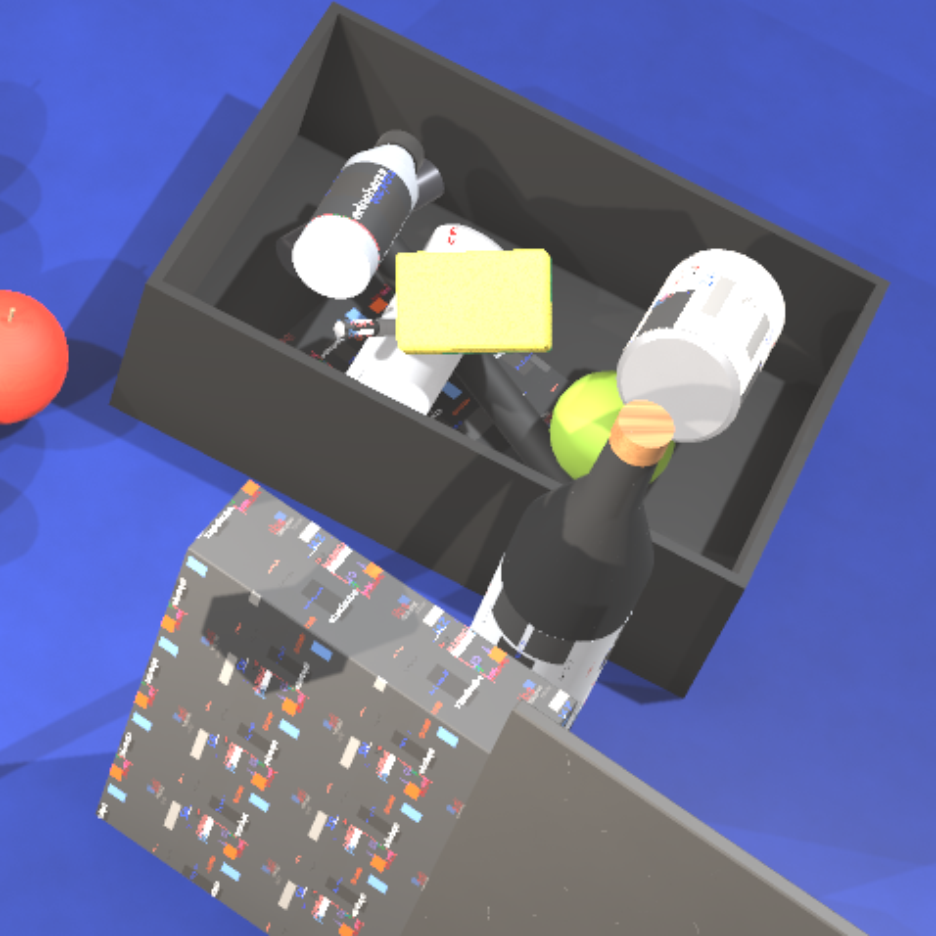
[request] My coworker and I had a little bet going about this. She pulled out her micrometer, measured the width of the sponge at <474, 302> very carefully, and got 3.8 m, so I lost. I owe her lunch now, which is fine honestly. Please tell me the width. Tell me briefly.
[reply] I think there's been a mix-up: it looks like 0.06 m, not 3.8 m.
